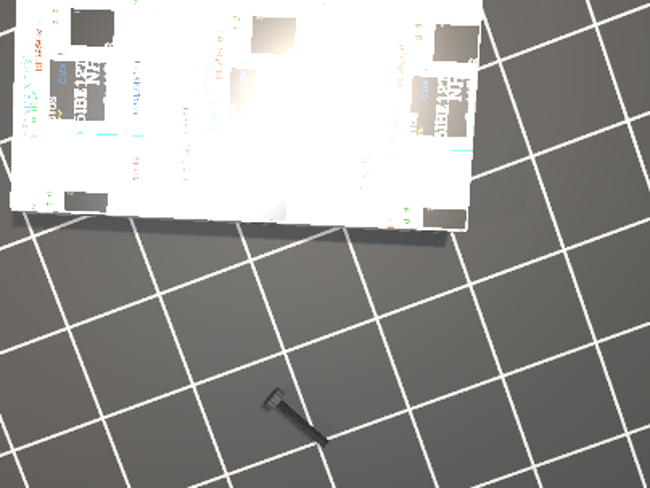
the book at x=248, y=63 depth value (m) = 0.329
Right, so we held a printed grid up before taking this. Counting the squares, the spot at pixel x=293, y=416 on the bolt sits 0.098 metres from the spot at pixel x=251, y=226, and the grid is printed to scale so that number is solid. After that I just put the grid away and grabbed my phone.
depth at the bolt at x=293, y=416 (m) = 0.35
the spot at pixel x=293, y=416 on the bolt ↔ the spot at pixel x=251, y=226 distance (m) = 0.098
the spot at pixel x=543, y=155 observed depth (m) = 0.376
